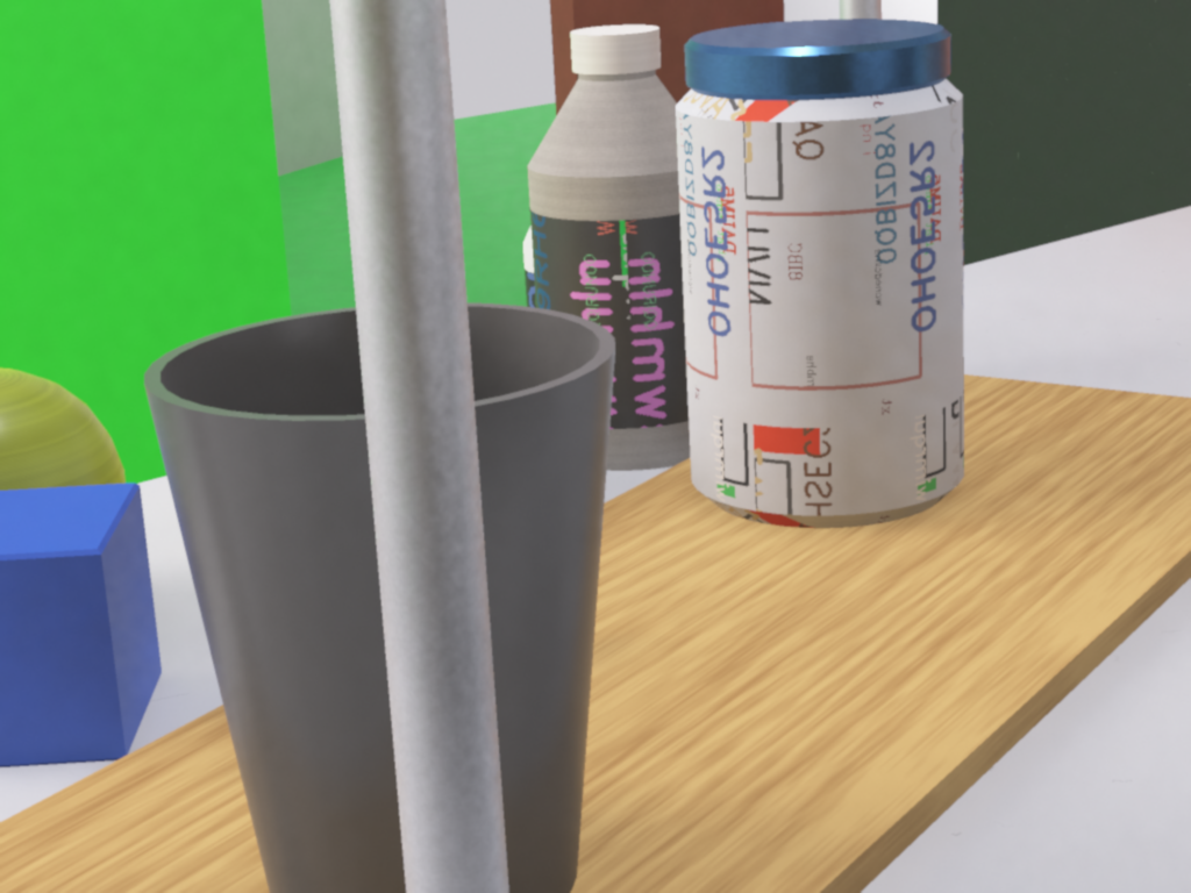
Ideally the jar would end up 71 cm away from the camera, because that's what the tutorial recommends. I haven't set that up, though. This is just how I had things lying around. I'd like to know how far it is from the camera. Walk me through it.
Physical span ≈ 15.4 cm
Edges: (818, 20), (821, 527)
Span in the image = √((821 - 818)² + (527 - 20)²) = 507 px
Focal length ≈ 2190 px
Depth = focal length × physical span / span in the image = 2190 × 15.4 / 507 = 66.5 cm
